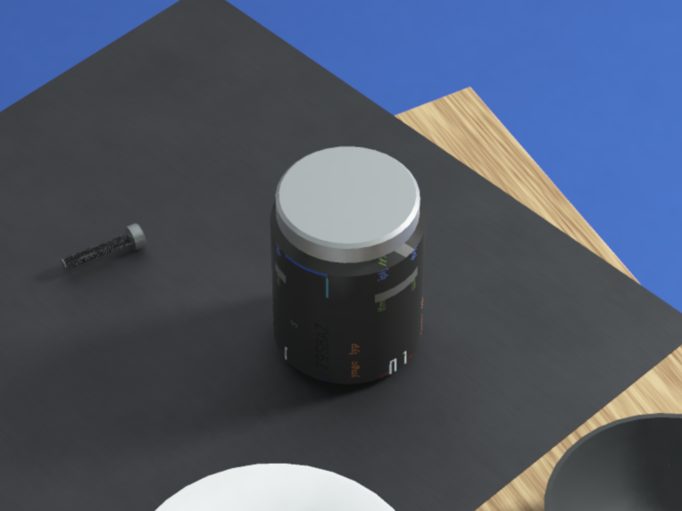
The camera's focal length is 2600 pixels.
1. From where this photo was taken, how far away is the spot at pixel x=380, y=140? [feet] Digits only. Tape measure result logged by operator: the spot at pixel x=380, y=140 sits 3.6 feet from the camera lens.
3.6
